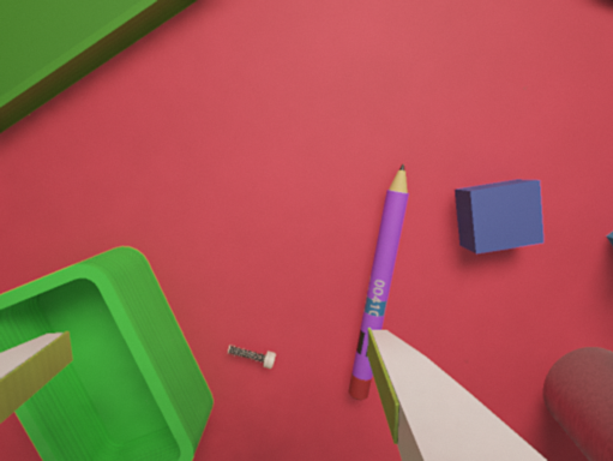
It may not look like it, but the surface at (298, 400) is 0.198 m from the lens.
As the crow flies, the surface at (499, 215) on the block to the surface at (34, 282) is 0.195 m.
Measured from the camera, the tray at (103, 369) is 0.192 m away.
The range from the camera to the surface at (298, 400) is 0.198 m.
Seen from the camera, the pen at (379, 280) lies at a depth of 0.178 m.
